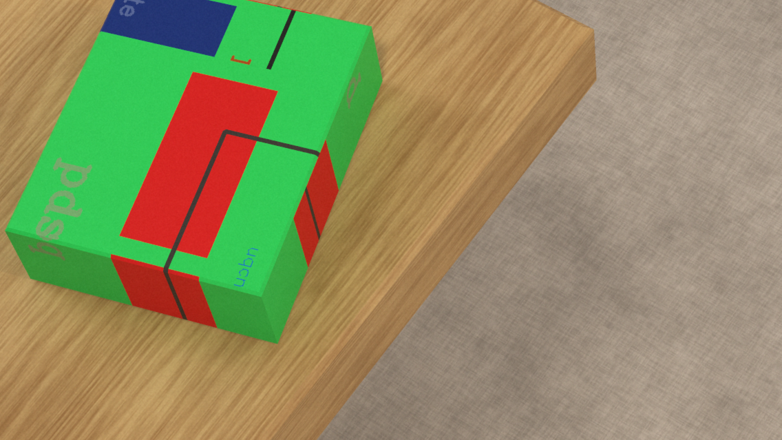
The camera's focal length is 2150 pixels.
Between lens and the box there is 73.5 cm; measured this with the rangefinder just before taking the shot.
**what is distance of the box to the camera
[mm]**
735

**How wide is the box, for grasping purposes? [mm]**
100

